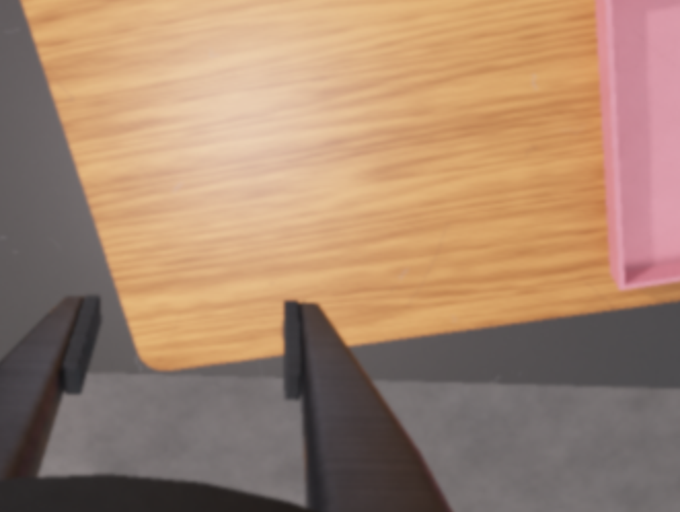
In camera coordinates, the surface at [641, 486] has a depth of 135.1 cm.
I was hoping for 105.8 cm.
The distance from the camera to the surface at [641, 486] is 135.1 cm.
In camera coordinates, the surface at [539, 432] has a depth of 128.6 cm.
